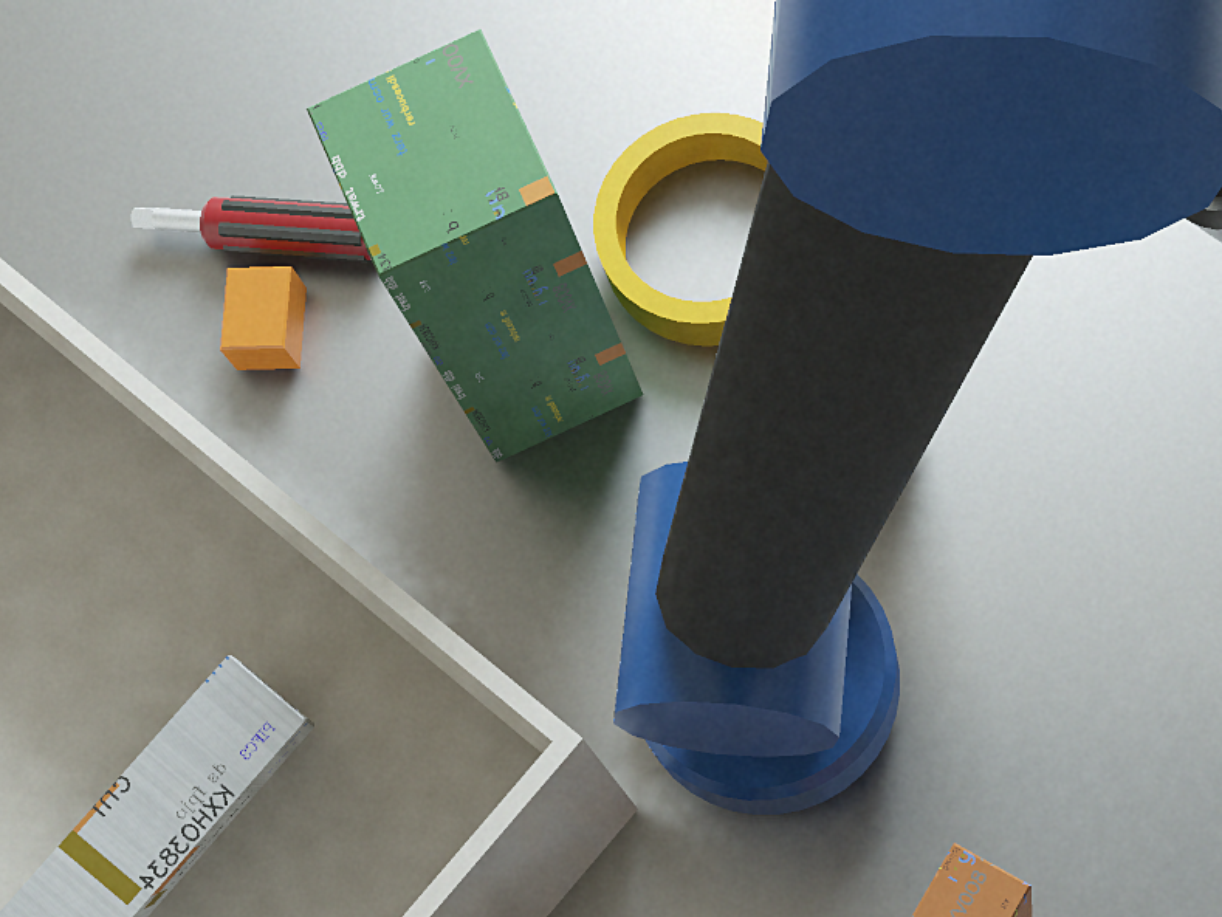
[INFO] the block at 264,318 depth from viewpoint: 989 millimetres
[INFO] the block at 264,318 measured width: 32 millimetres
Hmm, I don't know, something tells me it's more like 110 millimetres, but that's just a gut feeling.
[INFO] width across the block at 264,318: 32 millimetres
